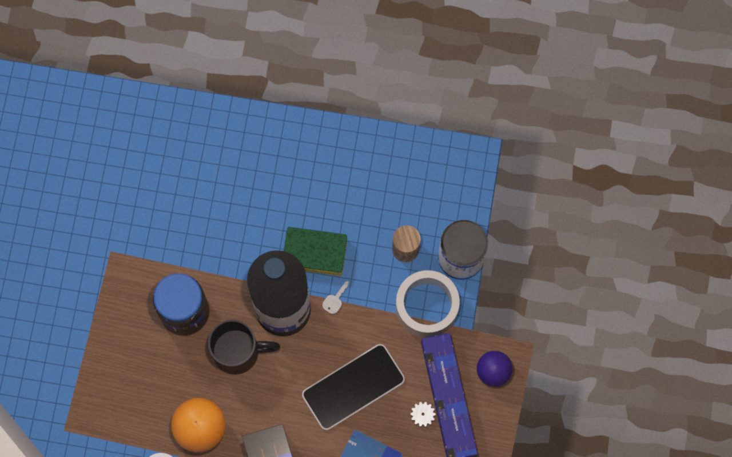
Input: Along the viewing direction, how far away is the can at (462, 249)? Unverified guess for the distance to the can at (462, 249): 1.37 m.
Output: Around 2.88 m.
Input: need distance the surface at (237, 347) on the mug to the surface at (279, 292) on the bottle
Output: Around 0.27 m.
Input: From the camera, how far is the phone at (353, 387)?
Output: Around 2.93 m.
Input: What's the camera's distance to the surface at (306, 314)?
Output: Around 2.9 m.
